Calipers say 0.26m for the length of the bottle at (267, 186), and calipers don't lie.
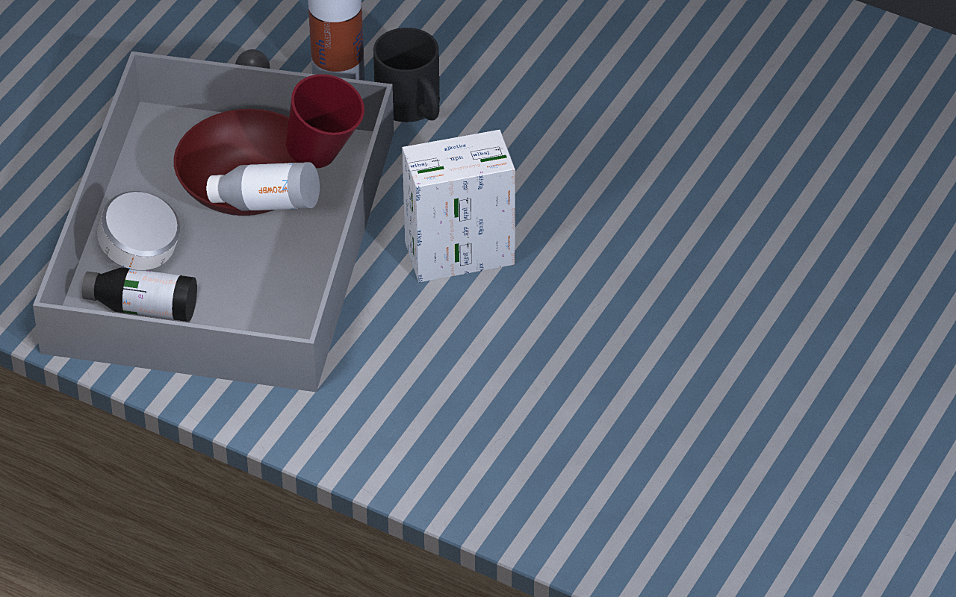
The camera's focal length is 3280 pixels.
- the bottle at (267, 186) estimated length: 0.26m
